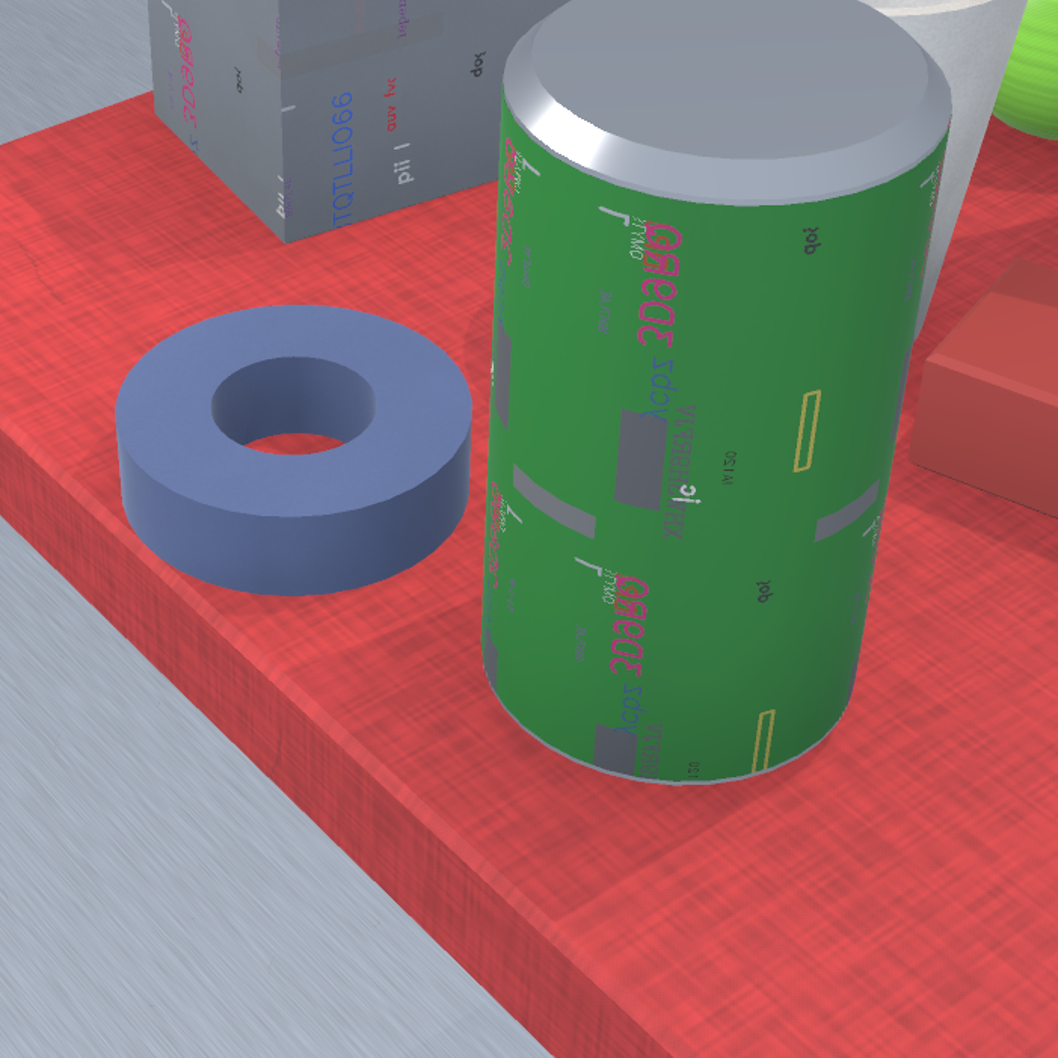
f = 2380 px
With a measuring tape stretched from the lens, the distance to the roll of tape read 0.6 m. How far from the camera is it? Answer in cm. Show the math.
Distance ~ 60.0 cm (from the question)
No estimate is needed, so the answer is 60.0 cm.
